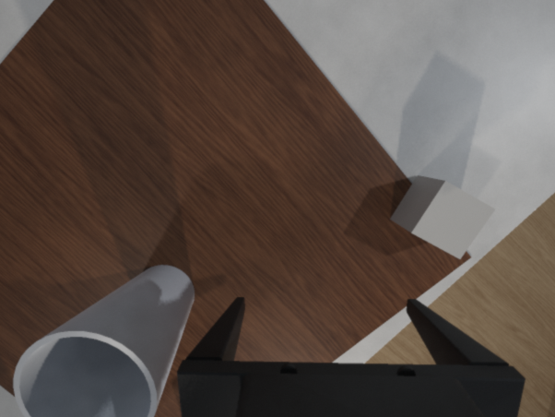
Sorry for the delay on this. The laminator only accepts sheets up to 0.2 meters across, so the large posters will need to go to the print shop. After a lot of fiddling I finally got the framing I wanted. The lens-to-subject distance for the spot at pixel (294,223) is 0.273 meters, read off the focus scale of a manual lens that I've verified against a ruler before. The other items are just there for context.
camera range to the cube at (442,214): 0.225 meters
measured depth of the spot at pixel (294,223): 0.273 meters
